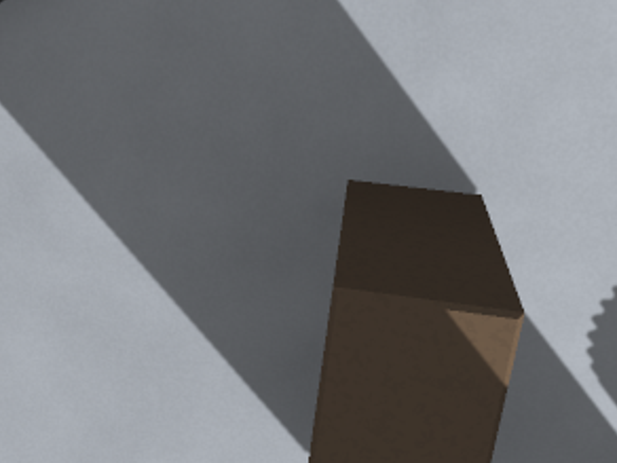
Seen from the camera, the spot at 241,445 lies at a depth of 20.9 cm.
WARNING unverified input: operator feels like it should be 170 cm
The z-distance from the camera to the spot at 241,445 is 20.9 cm.
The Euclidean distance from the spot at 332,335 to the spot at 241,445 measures 8.5 cm.
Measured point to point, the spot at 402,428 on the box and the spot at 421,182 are 6.5 cm apart.
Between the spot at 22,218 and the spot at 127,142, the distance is 3 cm.
